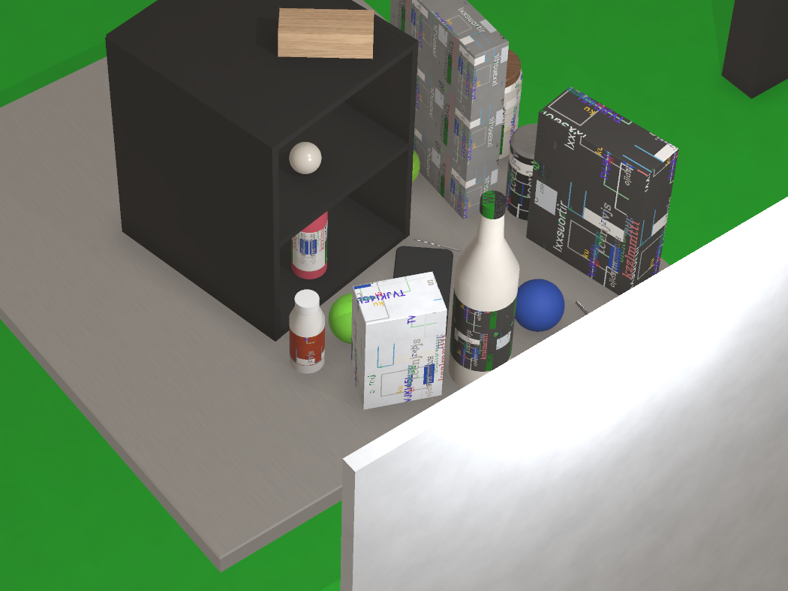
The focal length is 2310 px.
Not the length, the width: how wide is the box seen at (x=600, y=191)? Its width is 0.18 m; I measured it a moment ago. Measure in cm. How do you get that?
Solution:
Real size = 18.0 cm (your figure)
So the width is 18.0 cm.
